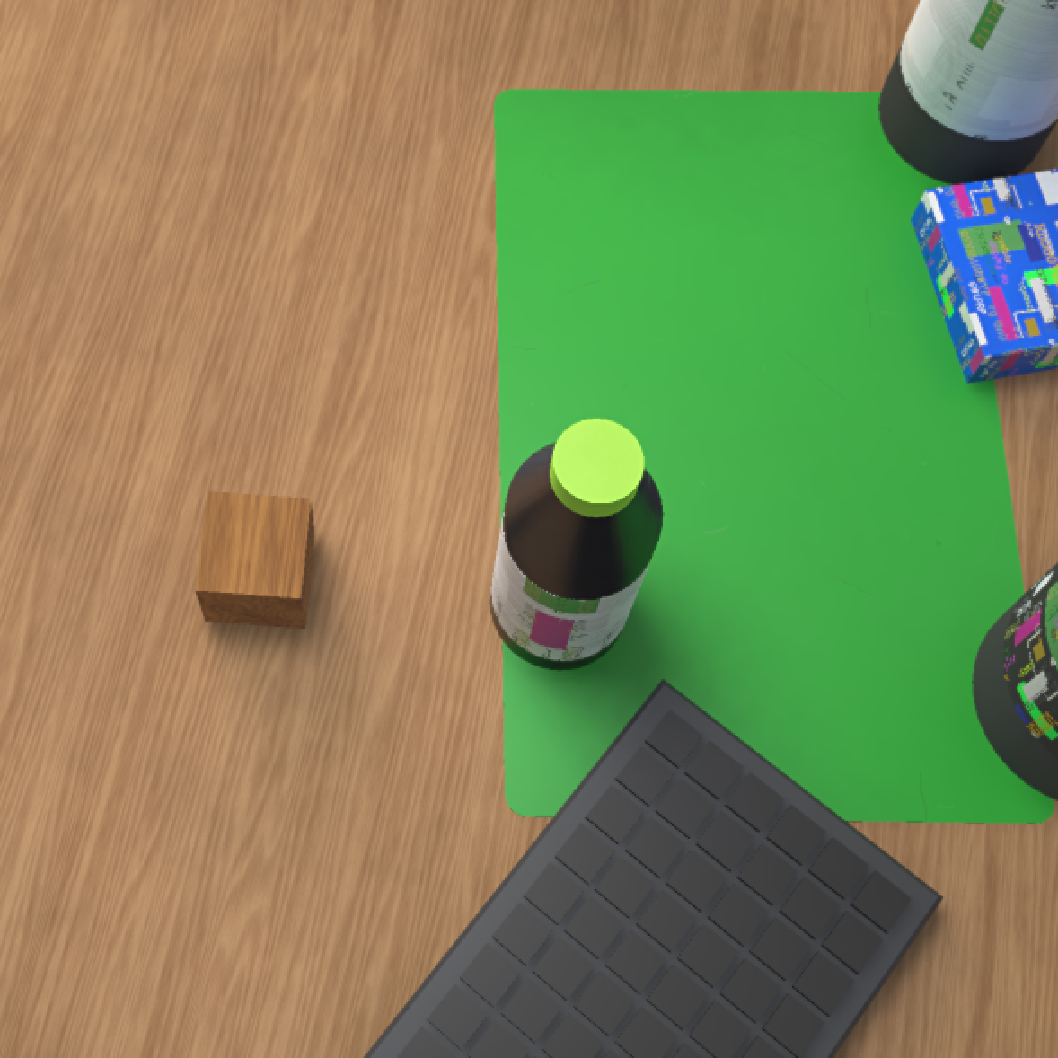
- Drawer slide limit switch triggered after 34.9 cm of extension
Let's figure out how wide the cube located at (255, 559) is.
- 4.4 cm
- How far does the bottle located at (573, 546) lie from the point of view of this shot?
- 61.2 cm
